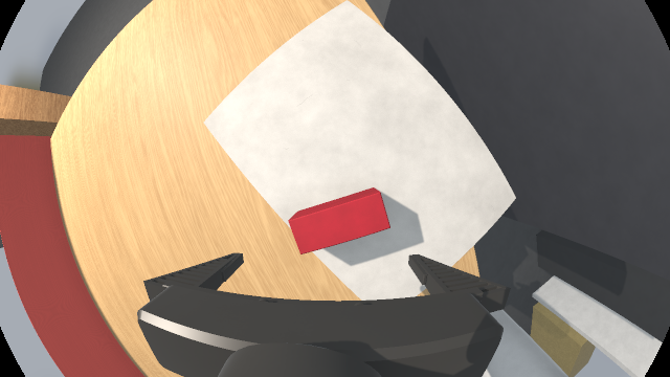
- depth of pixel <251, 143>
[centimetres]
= 30.1
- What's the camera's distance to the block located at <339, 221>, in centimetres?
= 24.7
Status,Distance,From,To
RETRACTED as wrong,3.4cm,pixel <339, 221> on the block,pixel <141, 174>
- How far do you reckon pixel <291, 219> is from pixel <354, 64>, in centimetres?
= 22.6
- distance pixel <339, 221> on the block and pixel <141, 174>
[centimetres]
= 37.9
